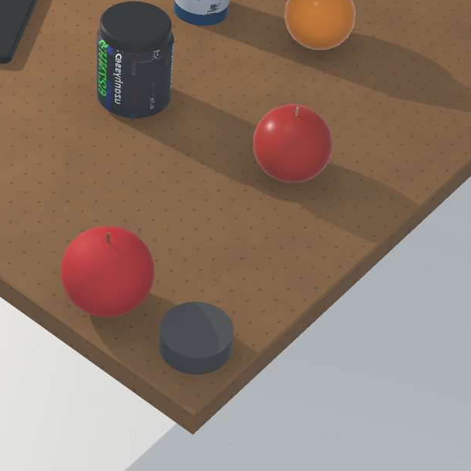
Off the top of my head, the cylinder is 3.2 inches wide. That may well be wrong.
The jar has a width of 2.9 inches.
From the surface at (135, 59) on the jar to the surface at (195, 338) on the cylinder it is 12.3 inches.
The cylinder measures 2.4 inches across.
